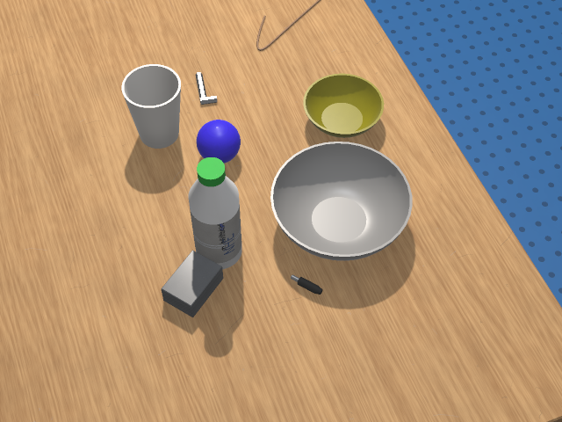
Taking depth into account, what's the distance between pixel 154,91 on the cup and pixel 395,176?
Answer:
33.3 cm
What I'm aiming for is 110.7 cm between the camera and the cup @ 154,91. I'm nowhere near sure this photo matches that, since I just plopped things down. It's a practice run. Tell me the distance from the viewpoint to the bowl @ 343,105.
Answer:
118.9 cm
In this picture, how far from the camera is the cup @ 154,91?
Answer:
113.9 cm
